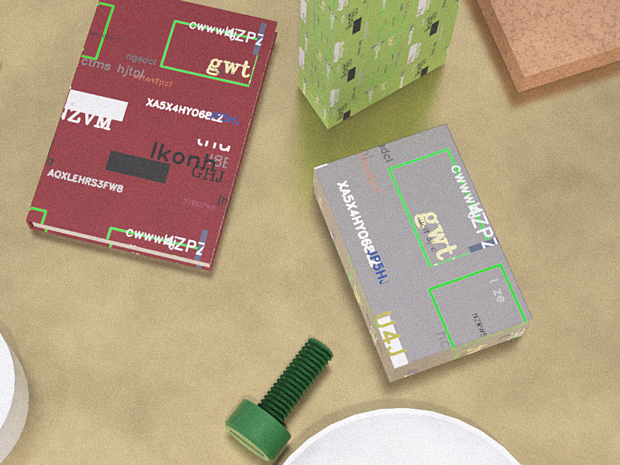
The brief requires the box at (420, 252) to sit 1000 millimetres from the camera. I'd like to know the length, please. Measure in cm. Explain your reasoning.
Depth ≈ 83.9 cm
Opposite edges: (379, 145), (463, 355)
Size in the image = √((463 - 379)² + (355 - 145)²) = 226 px
Focal length ≈ 1330 px
Actual size = depth · size in the image / focal length = 83.9 · 226 / 1330 = 14.3 cm
